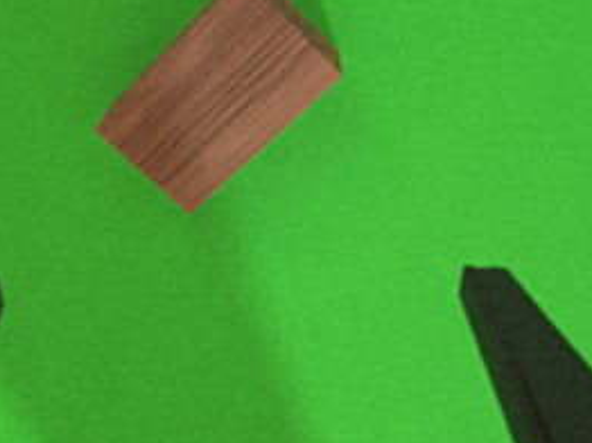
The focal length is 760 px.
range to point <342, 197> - 24.8 cm
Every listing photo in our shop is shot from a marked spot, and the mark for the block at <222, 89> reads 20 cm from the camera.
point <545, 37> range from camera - 21.7 cm
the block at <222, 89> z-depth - 20 cm
